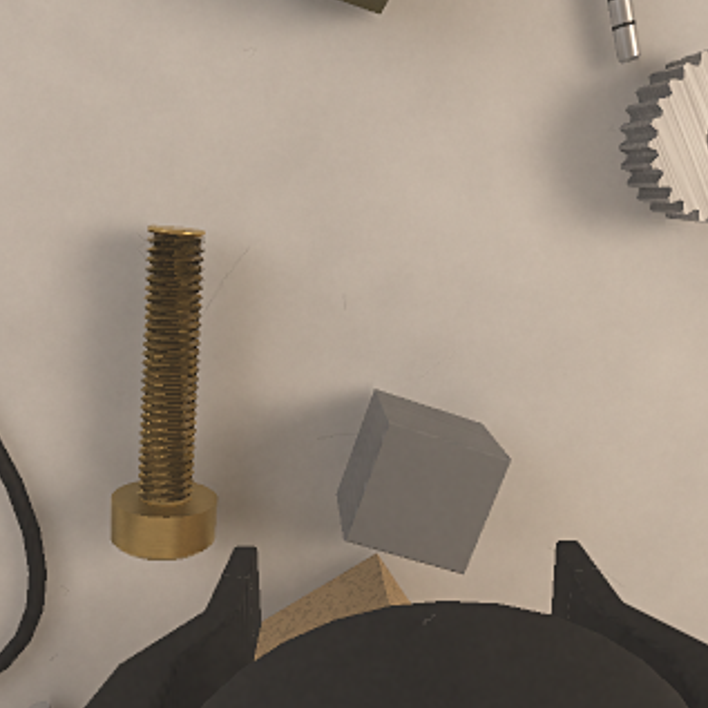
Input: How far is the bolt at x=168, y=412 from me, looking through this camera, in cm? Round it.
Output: 23 cm.
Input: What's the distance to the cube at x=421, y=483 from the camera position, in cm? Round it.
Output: 22 cm.
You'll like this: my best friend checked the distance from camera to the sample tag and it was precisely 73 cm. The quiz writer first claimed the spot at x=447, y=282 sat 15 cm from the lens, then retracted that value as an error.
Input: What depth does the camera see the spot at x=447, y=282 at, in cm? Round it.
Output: 25 cm.
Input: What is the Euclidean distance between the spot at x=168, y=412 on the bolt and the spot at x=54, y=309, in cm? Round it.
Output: 5 cm.
